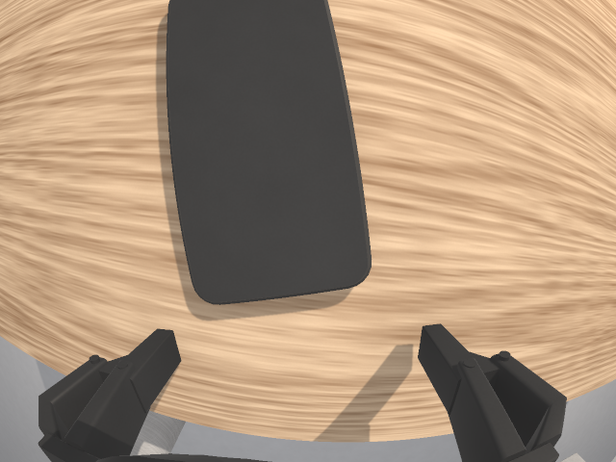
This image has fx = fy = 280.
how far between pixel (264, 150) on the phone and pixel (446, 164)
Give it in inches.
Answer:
3 inches.
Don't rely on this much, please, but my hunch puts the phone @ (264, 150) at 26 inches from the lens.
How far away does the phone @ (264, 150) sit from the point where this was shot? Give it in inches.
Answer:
4 inches.
